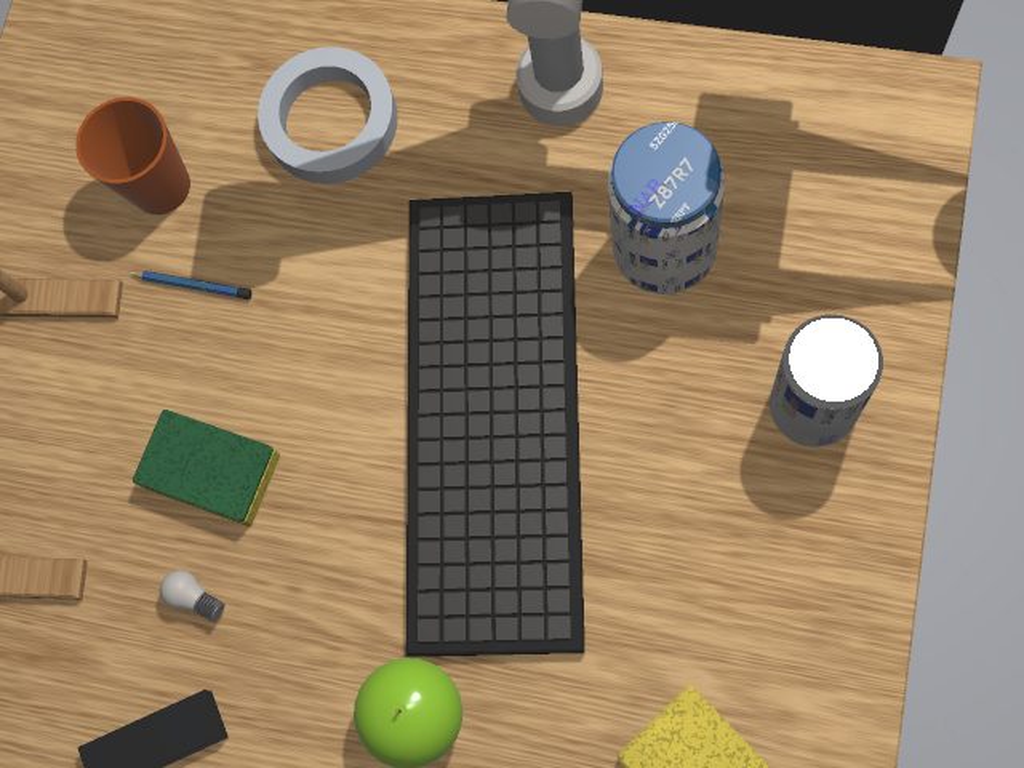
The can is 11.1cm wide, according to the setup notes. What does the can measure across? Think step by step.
True size = 11.1 cm (from the question)
There's nothing to calculate: the width is 11.1 cm.
